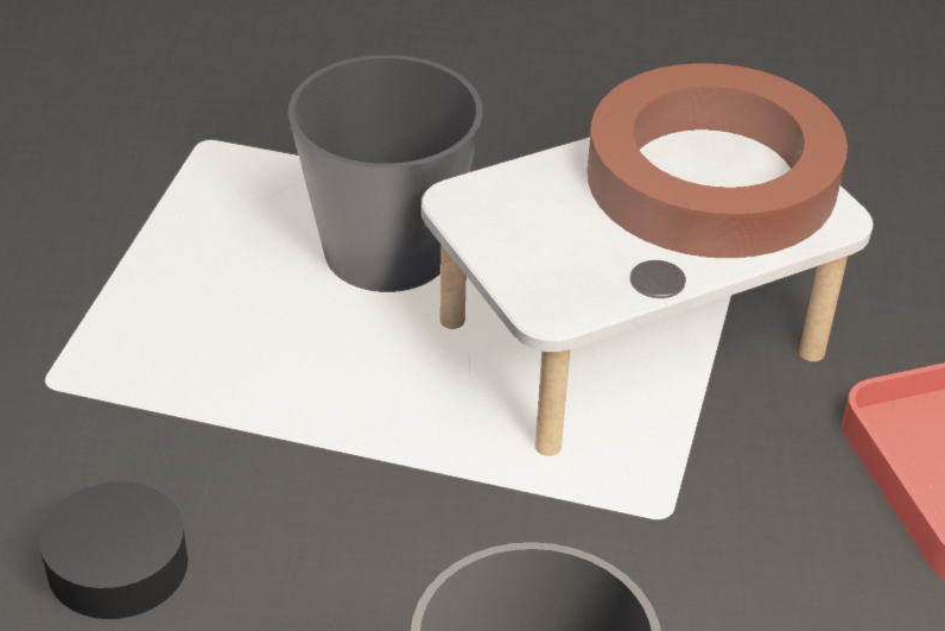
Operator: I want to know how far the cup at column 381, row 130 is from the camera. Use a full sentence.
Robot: Seen from the camera, the cup at column 381, row 130 lies at a depth of 854 millimeters.
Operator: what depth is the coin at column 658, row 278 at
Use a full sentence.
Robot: The coin at column 658, row 278 has a depth from the camera of 732 millimeters.
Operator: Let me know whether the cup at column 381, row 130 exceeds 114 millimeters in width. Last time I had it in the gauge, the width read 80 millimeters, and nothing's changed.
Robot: Nope.
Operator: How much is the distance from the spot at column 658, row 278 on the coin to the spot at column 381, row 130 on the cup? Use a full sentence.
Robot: The vector from the spot at column 658, row 278 on the coin to the spot at column 381, row 130 on the cup has a length of 192 millimeters.
